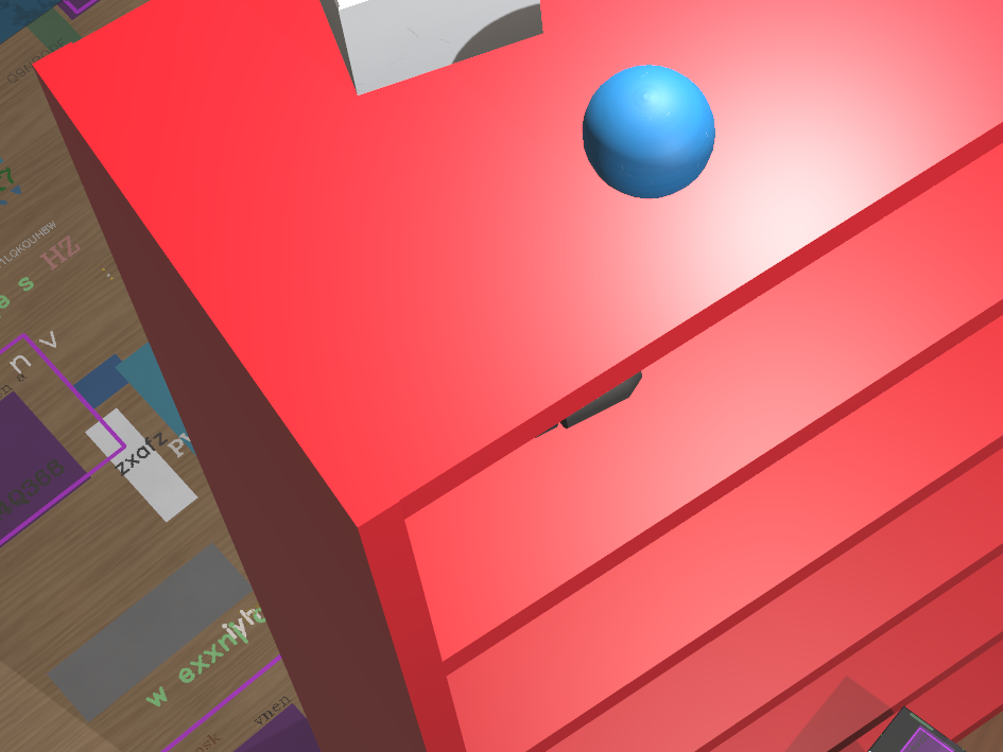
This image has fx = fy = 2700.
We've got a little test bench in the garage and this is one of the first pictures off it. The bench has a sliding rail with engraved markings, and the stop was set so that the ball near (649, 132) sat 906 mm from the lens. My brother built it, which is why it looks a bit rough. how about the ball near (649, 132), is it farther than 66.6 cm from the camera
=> Yes.
